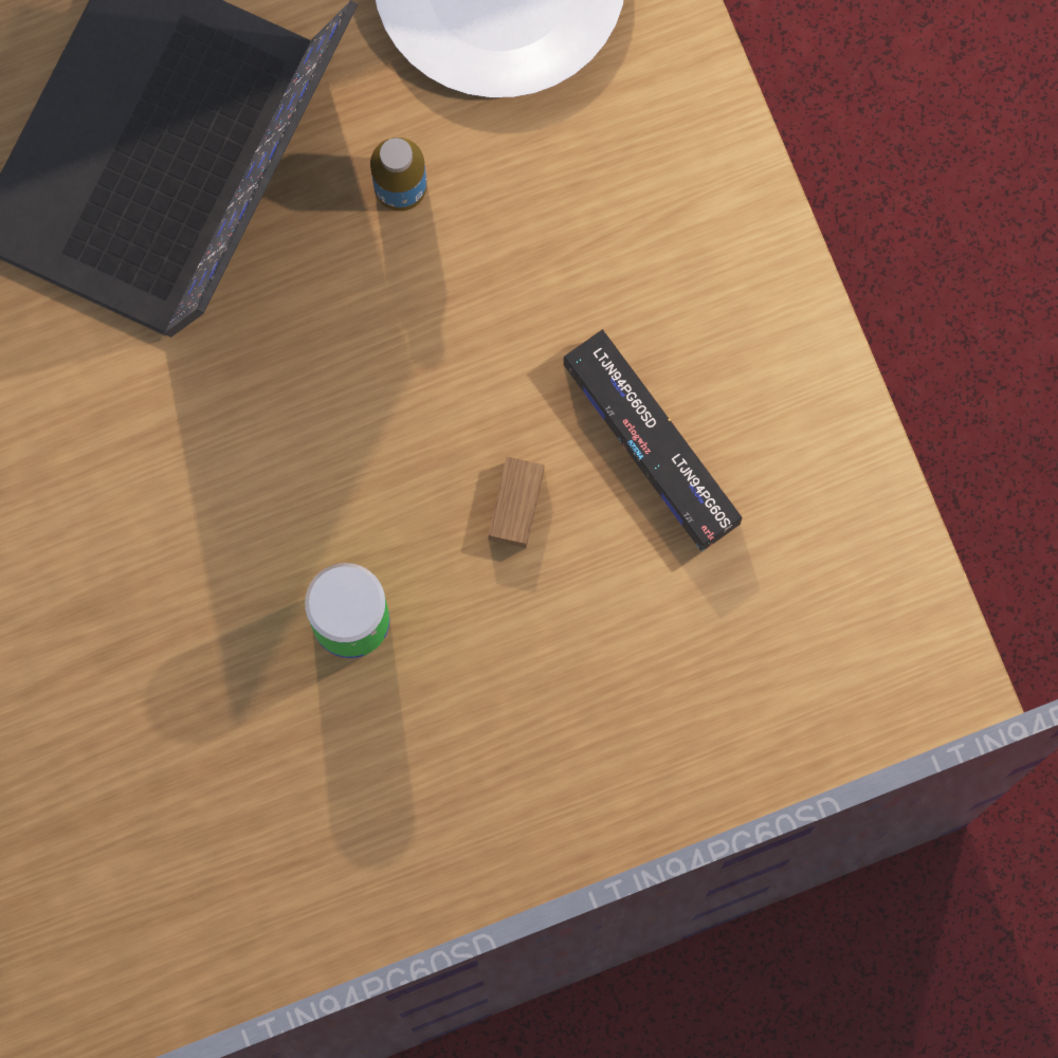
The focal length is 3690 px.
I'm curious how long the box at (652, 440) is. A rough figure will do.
0.2m.
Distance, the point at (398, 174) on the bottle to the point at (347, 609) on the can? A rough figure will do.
0.4m.
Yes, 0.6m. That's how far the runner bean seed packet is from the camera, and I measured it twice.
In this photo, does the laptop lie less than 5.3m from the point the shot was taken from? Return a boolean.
True
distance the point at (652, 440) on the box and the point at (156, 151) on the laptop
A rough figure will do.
0.6m.
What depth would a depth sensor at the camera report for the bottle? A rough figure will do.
3.5m.
